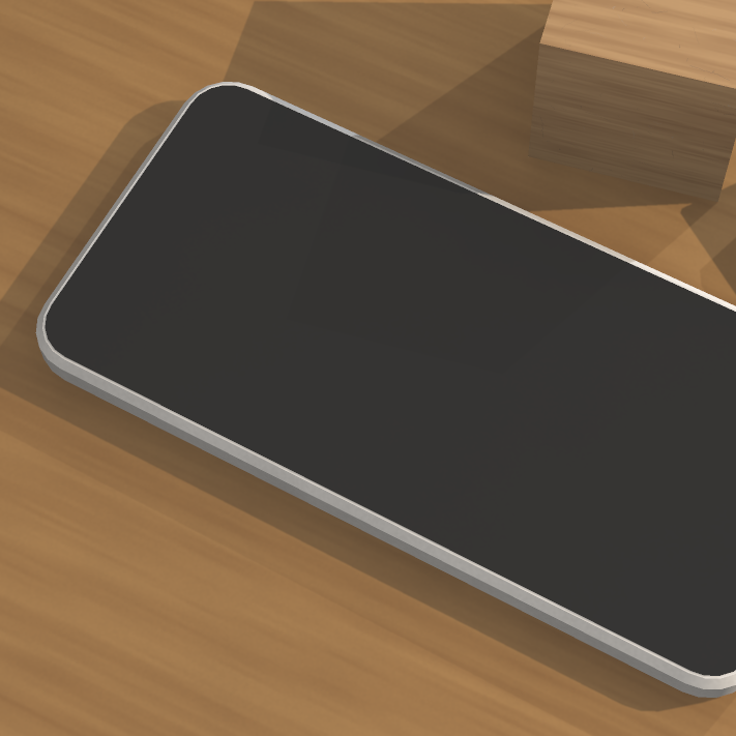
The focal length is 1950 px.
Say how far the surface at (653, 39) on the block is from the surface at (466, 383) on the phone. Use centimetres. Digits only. 7.3
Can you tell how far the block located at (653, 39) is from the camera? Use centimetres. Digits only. 36.1
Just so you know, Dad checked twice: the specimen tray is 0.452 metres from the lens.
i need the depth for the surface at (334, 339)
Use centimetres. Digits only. 37
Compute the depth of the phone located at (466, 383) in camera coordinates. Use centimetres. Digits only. 36.5
